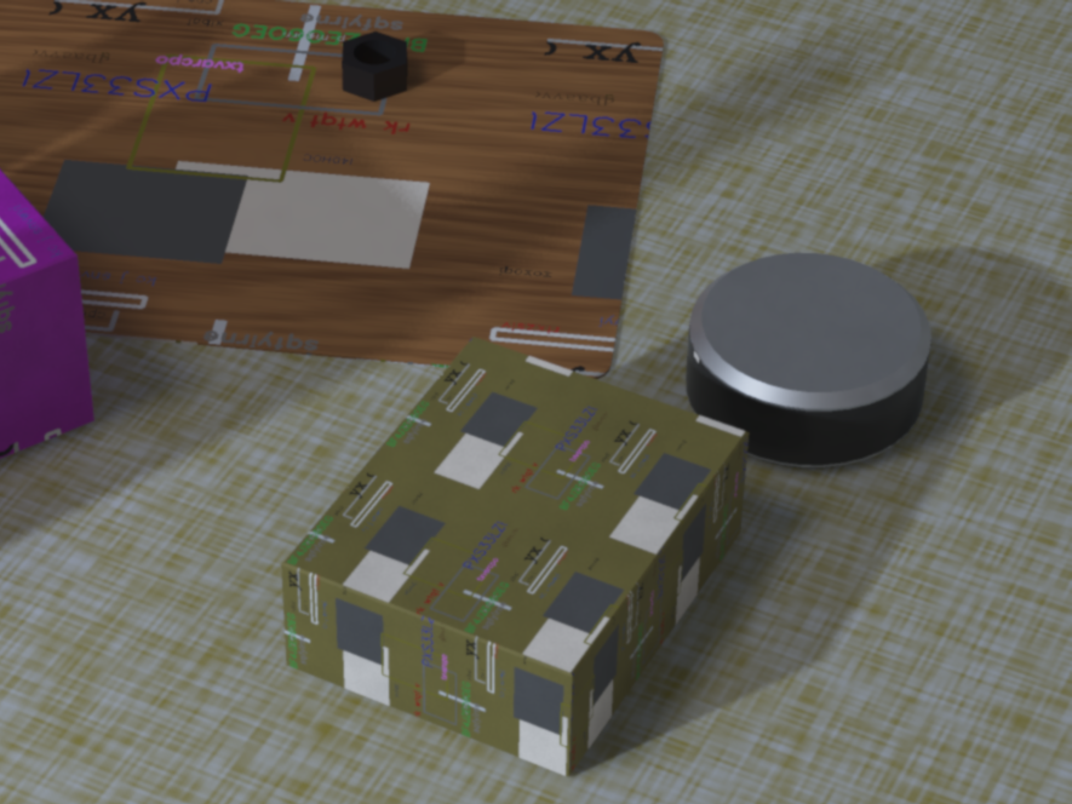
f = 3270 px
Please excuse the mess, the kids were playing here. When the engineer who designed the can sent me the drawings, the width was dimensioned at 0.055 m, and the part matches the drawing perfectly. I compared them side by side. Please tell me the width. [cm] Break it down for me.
Real size = 5.5 cm, as given
So the width is 5.5 cm.
